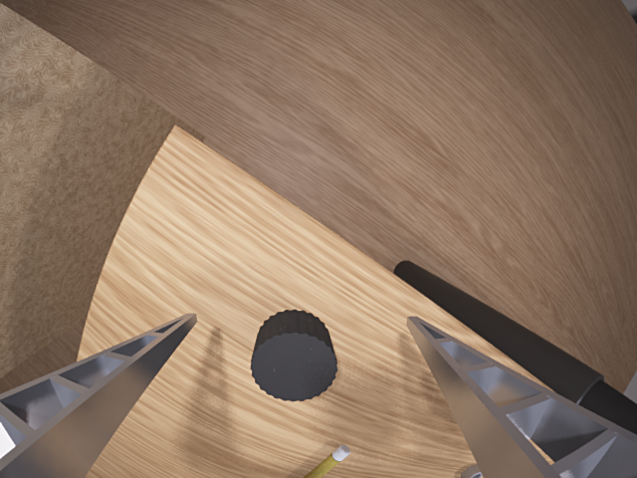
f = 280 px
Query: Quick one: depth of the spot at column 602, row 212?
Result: ~1050 mm
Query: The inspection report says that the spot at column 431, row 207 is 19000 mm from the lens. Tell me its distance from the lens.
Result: It looks closer to 938 mm, so I'd double-check that 19000 mm.
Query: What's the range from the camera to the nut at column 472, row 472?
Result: ~203 mm
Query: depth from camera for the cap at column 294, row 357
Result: ~135 mm
